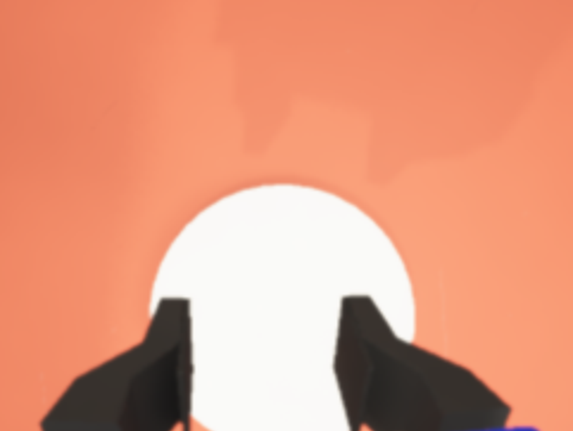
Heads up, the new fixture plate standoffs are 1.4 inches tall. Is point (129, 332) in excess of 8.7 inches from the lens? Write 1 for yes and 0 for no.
0

